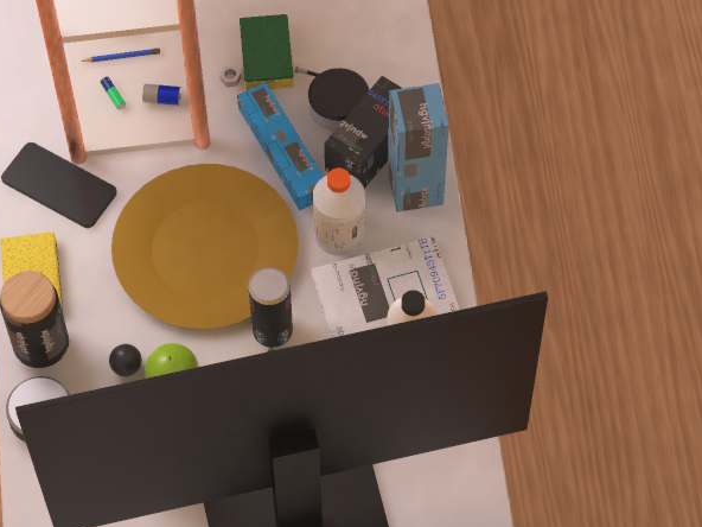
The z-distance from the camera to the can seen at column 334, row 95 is 3.14 meters.
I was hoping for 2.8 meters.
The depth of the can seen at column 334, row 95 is 3.14 meters.
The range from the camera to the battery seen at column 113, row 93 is 3.15 meters.
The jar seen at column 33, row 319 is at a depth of 2.87 meters.
